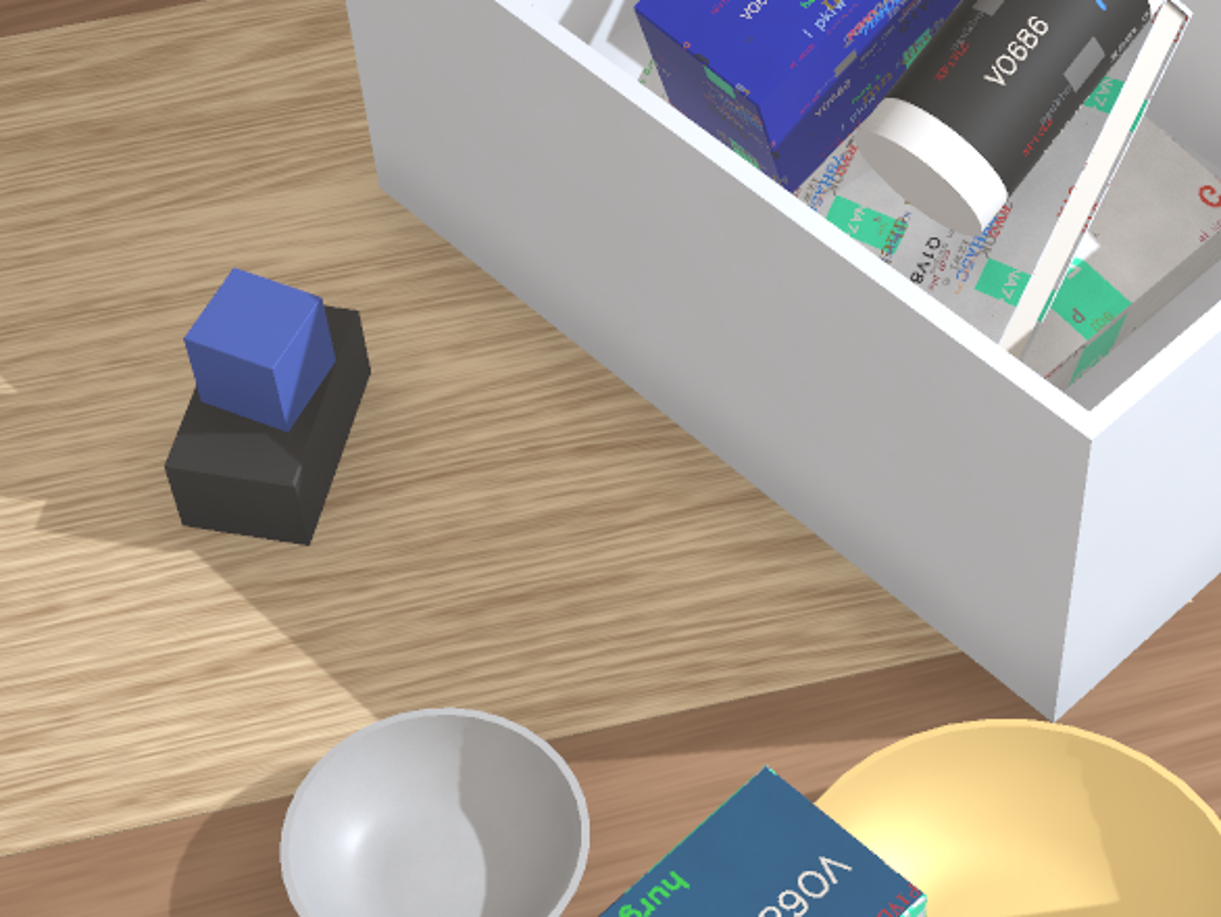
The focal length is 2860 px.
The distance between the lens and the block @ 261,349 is 105.7 cm.
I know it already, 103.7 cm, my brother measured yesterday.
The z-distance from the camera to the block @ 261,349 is 103.7 cm.
